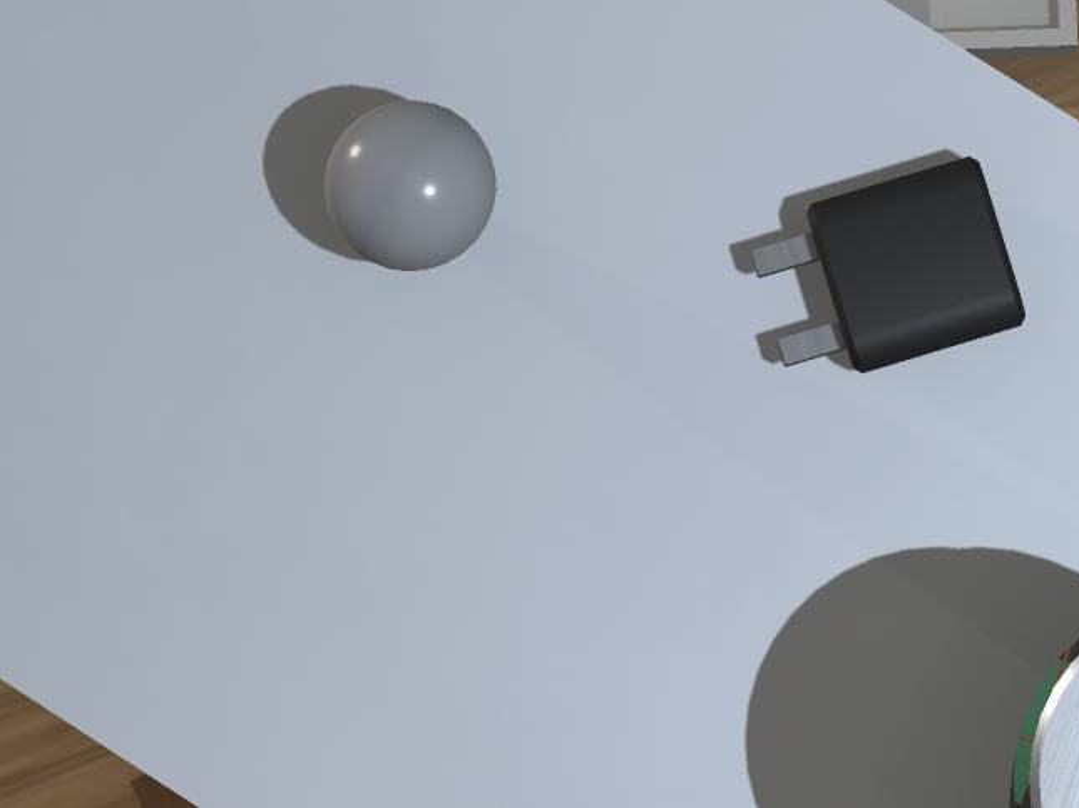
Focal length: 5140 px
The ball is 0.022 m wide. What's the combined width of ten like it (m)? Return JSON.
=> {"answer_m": 0.22}
